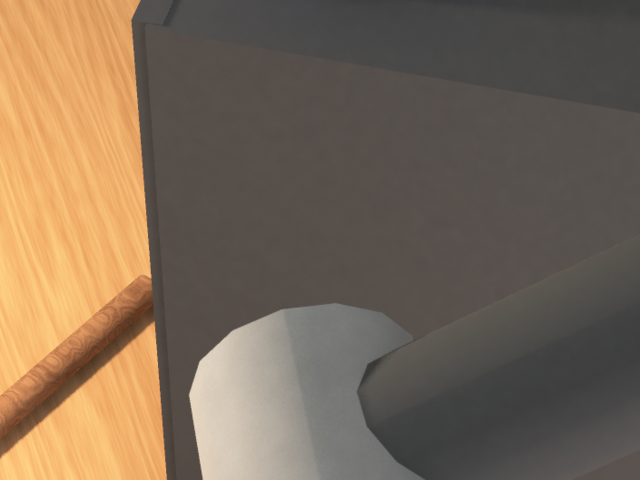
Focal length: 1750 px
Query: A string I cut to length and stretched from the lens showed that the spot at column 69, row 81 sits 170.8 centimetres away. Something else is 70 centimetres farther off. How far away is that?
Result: That would be 240.8 centimetres.
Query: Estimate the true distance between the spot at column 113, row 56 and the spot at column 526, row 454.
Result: Straight line: 119.1 centimetres.
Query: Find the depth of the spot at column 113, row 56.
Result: The depth is 173.4 centimetres.
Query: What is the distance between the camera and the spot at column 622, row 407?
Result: The depth is 59.4 centimetres.
